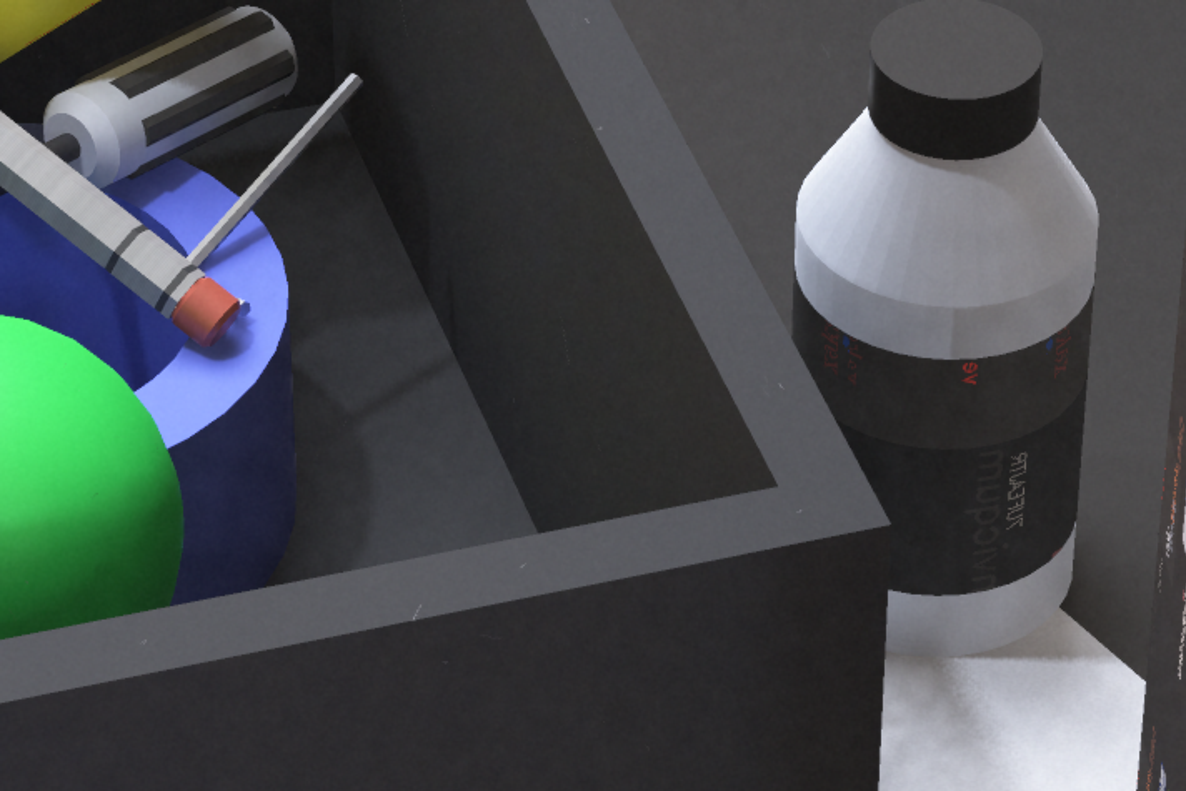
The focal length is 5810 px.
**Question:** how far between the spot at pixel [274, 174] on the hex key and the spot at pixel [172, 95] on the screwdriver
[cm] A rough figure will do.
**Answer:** 3 cm

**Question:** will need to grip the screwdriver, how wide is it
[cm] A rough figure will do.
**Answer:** 2 cm

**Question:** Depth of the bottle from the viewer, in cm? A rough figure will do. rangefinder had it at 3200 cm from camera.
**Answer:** Roughly 101 cm. The 3200 cm figure must have the wrong number or unit.

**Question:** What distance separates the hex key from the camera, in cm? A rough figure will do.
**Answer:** 106 cm

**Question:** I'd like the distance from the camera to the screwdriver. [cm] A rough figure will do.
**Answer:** 107 cm

